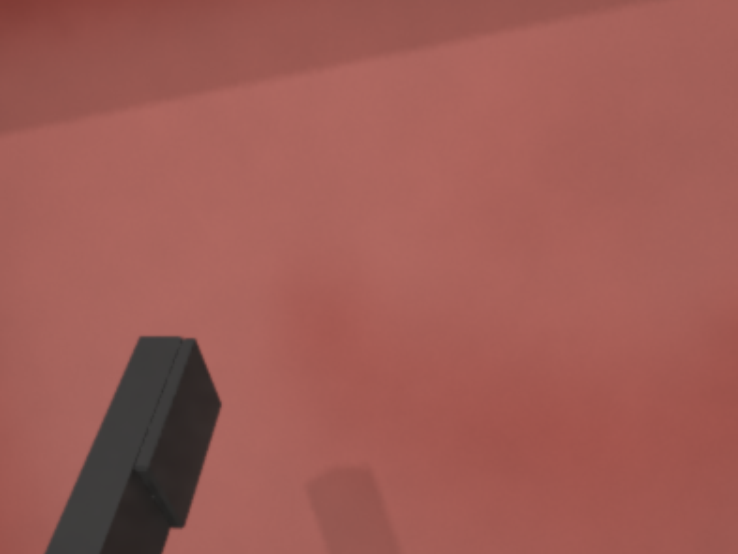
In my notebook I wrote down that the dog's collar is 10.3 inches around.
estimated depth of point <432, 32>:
5.8 inches.
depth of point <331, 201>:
6.2 inches.
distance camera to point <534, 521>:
6.2 inches.
